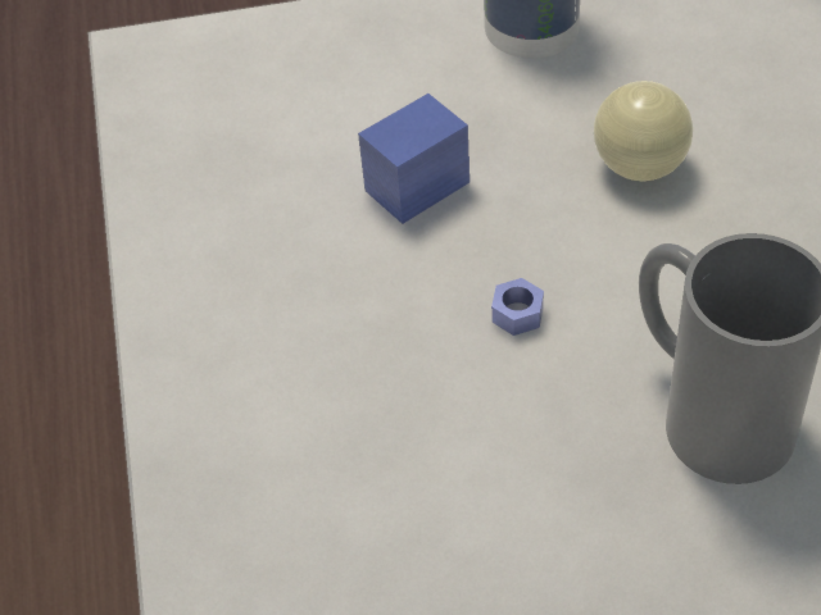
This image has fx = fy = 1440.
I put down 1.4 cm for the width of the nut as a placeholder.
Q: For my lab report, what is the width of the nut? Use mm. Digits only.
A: 27
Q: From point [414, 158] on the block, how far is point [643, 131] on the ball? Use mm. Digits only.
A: 127
